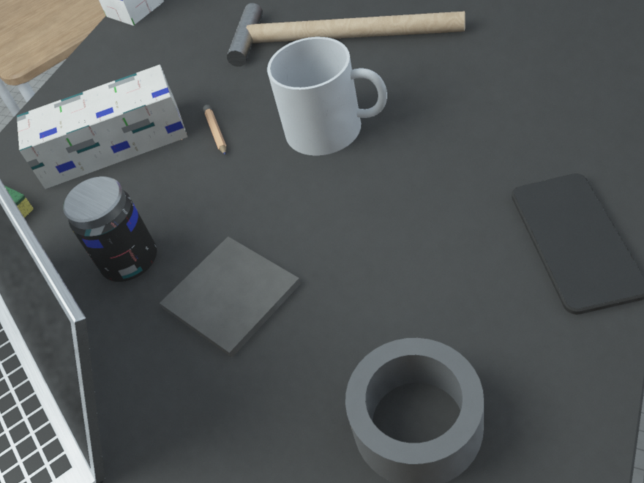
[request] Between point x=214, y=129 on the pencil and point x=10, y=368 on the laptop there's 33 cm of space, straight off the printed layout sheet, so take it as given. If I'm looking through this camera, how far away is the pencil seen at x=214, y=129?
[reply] The depth is 79.8 cm.
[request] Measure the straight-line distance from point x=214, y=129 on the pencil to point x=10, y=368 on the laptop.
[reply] It's 33 cm.
